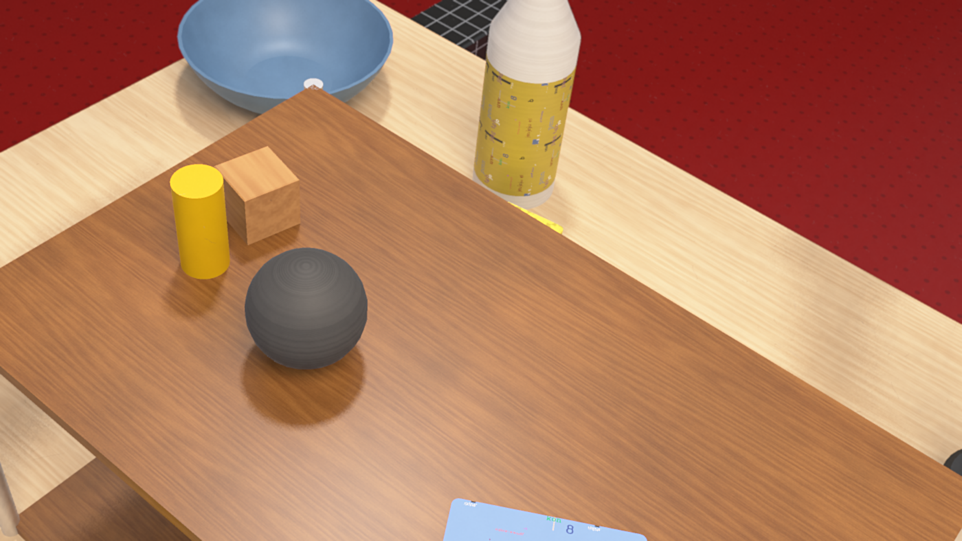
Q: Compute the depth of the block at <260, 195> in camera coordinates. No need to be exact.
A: 23 in
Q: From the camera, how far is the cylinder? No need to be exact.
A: 22 in
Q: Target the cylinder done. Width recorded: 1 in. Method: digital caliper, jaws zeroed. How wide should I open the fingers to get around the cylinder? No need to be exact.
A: 1 in
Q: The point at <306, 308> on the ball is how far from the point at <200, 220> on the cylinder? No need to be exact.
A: 3 in
